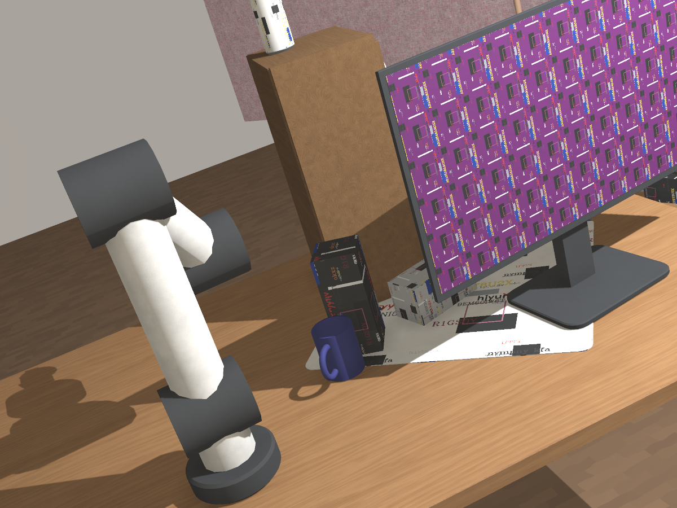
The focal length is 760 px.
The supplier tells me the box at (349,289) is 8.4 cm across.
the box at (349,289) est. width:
8.4 cm.
